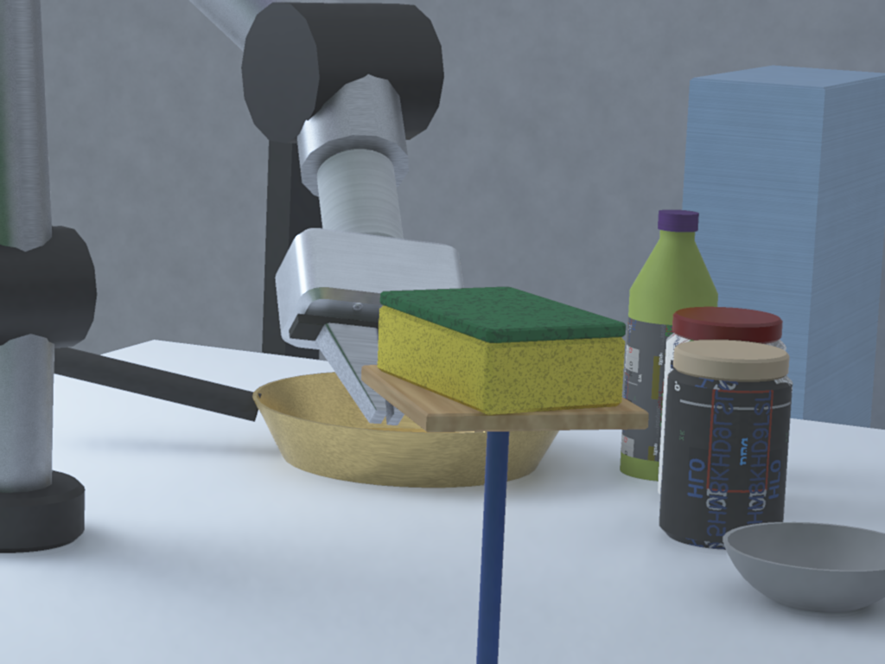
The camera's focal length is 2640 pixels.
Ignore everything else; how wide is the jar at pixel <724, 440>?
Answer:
8.2cm
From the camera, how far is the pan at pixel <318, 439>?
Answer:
189.1cm
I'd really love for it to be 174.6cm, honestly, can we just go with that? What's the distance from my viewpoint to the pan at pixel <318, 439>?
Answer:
189.1cm
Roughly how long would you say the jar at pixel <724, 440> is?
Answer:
14.1cm
